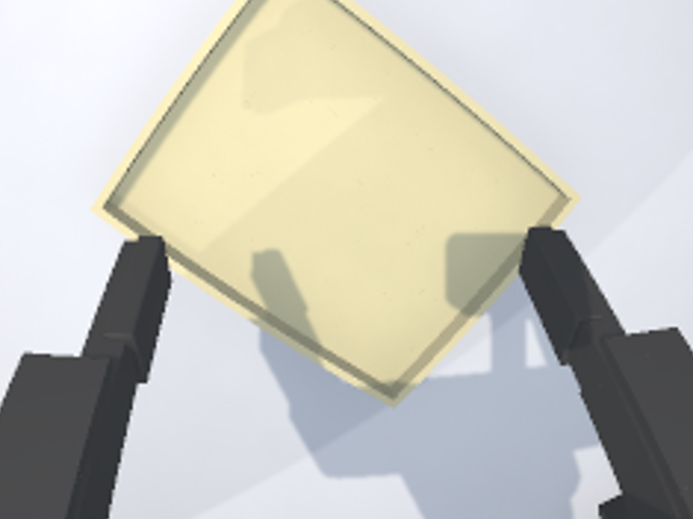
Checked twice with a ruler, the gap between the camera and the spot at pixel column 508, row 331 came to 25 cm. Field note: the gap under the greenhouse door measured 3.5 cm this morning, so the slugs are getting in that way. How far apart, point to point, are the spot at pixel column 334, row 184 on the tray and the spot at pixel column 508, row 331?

about 10.5 cm

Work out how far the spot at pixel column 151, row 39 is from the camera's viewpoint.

about 19 cm

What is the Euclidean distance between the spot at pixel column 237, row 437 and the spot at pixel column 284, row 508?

about 5.4 cm

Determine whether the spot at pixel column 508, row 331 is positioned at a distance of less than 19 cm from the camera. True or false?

false

